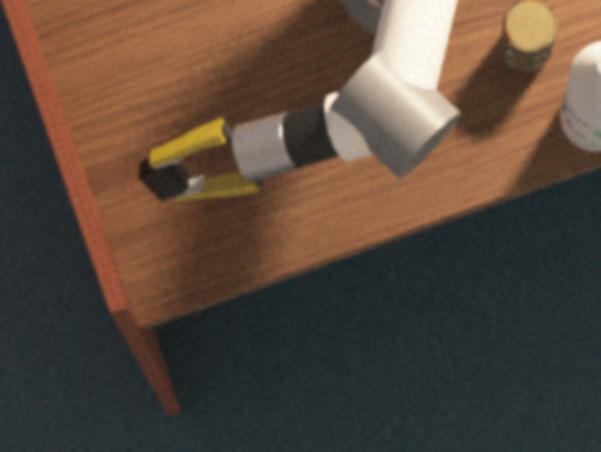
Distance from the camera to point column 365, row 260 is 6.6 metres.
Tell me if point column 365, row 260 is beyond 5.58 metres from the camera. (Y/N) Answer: Y
